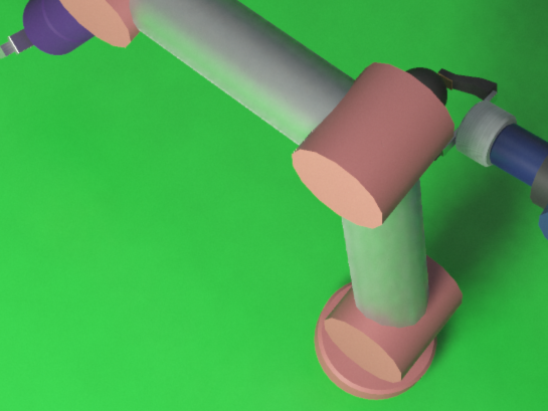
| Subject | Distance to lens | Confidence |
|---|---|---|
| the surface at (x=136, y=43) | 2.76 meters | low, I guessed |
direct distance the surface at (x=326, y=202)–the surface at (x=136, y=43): 0.57 meters
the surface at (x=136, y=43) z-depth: 2.31 meters
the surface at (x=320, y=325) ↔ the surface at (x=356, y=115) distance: 0.49 meters
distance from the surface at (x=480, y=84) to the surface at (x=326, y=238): 0.28 meters
